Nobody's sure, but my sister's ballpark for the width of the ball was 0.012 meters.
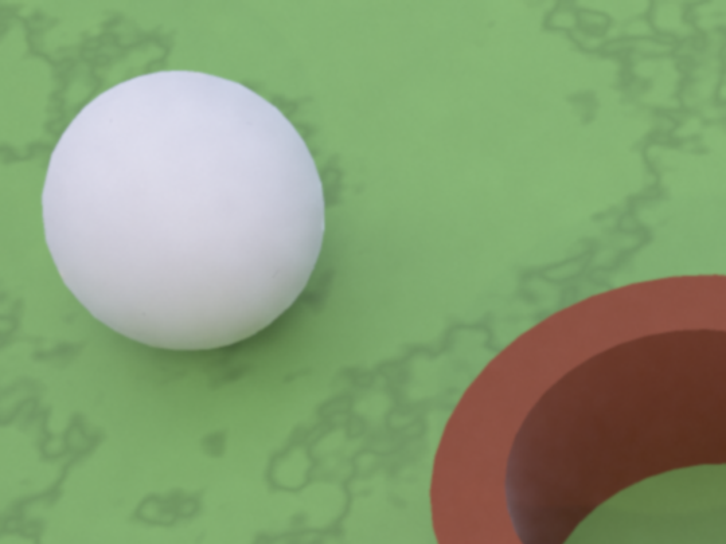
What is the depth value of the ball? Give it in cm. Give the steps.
True size ≈ 6.5 cm
Edges: (83, 110), (283, 310)
Size in the image = √((283 - 83)² + (310 - 110)²) = 283 px
Focal length ≈ 2570 px
Depth = focal length · true size / size in the image = 2570 · 6.5 / 283 = 59.0 cm
